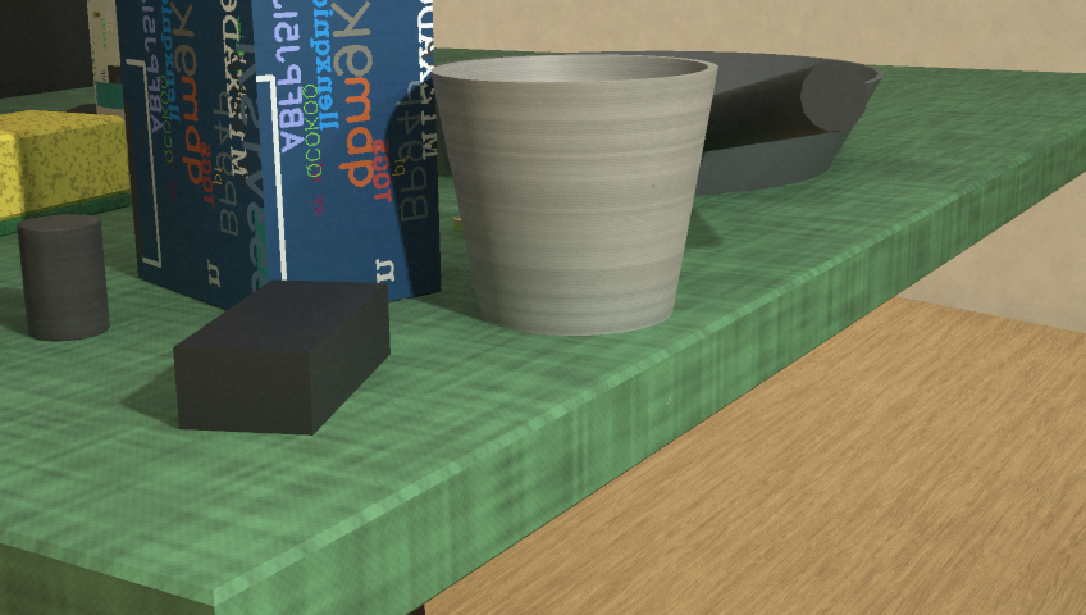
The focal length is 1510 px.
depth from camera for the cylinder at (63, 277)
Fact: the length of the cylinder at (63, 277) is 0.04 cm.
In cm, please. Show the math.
0.04 cm can't be right, so I'll go by the picture.
Physical span ≈ 3.7 cm
Edges: (58, 216), (70, 339)
Apparent span = √((70 - 58)² + (339 - 216)²) = 124 px
Depth = focal length · physical span / apparent span = 1510 · 3.7 / 124 = 45.1 cm
